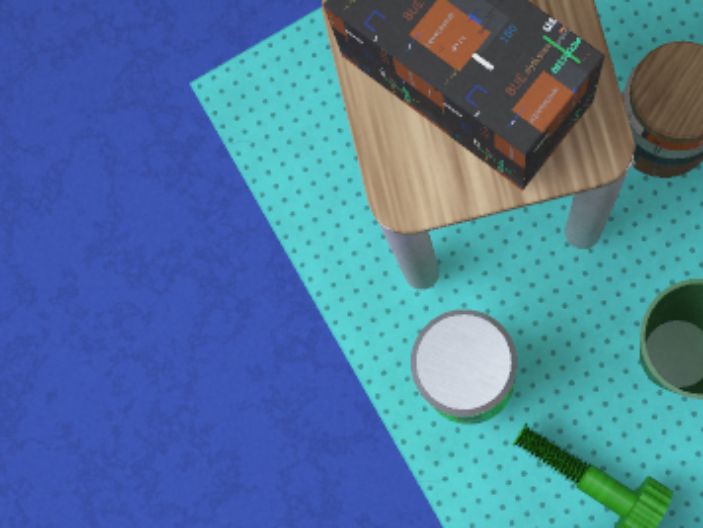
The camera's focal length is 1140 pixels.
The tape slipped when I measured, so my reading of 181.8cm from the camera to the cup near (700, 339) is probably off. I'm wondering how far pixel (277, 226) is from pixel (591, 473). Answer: 29cm.
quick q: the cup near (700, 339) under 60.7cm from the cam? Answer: Nope.
